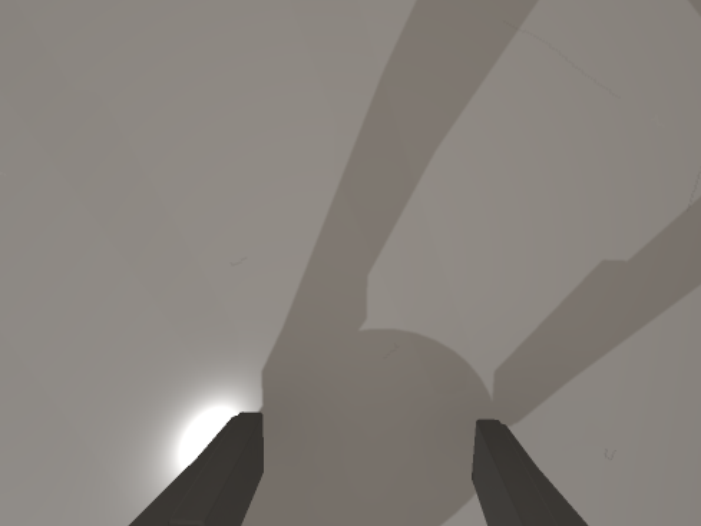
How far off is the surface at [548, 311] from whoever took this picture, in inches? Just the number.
4.5
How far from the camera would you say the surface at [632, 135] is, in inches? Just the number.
4.1
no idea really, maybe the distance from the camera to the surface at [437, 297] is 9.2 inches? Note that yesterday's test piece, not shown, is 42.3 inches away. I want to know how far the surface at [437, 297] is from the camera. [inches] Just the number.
4.6
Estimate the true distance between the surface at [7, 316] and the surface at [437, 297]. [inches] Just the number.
5.1
